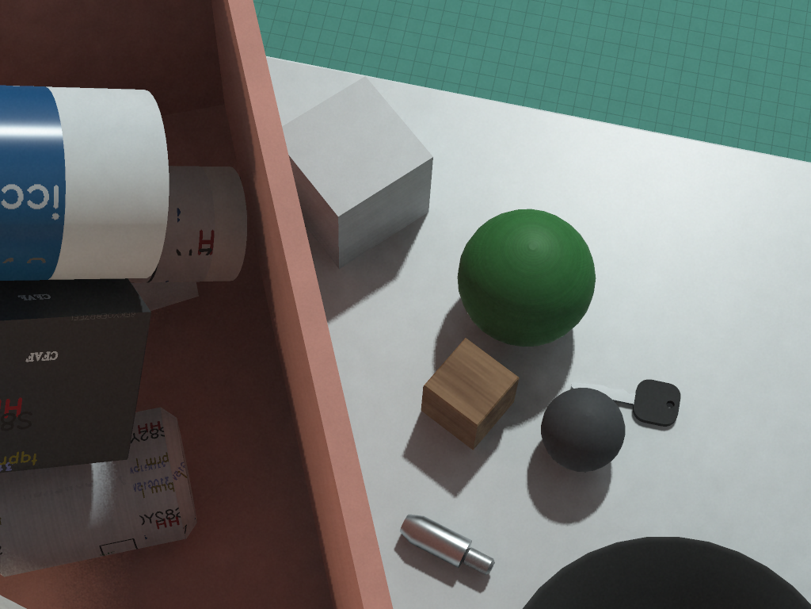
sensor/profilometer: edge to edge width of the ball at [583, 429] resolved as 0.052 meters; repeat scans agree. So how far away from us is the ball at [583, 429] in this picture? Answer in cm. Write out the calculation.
True span = 5.2 cm (as stated)
Endpoints: (541, 429), (624, 429)
Apparent span = 624 − 541 = 83 px
Focal length ≈ 1740 px
Distance = focal length × true span ÷ apparent span = 1740 × 5.2 ÷ 83 = 109.0 cm
